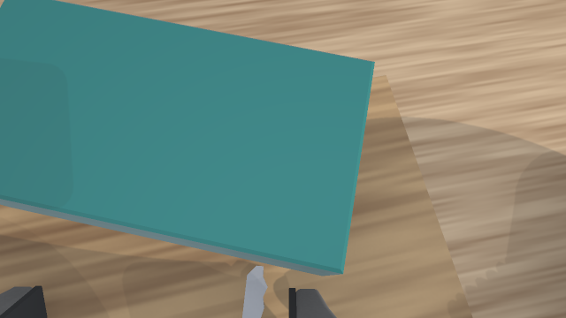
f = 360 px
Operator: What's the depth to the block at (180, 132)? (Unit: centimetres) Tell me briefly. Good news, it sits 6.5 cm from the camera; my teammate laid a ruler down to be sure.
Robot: The depth is 6.5 cm.
